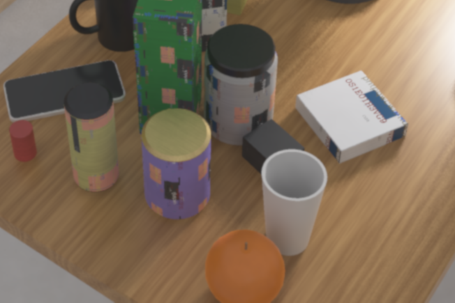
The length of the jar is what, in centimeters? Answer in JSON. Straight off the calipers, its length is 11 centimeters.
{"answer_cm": 11}
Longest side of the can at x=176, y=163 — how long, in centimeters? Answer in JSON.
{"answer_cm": 9}
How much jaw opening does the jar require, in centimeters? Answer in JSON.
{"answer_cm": 6}
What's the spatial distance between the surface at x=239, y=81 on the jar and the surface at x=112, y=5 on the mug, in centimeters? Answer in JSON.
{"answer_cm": 17}
